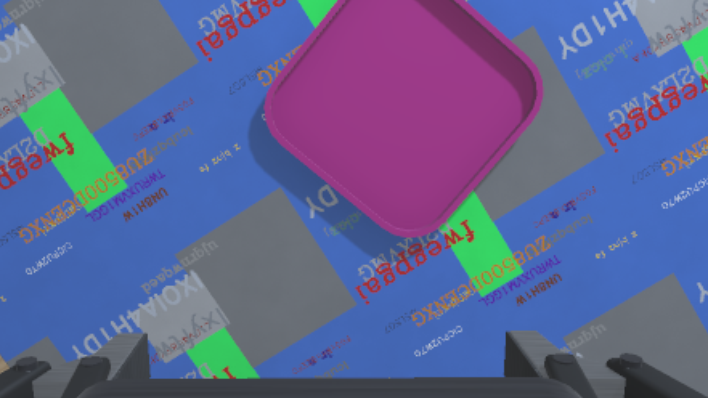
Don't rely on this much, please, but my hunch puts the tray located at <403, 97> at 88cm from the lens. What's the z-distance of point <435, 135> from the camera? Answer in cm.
46
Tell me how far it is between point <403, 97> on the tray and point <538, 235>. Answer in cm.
15
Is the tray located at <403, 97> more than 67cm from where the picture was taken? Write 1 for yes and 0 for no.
0
